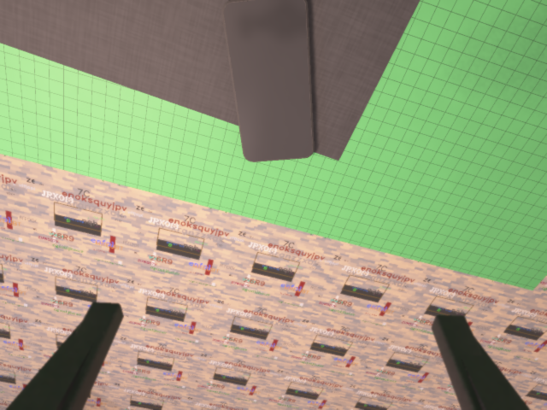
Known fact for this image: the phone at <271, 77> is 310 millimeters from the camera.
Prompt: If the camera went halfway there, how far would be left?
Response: 155 millimeters

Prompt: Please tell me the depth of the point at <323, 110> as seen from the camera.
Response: 331 millimeters

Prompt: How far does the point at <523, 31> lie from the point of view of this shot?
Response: 293 millimeters

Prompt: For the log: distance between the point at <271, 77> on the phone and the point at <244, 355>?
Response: 1335 millimeters

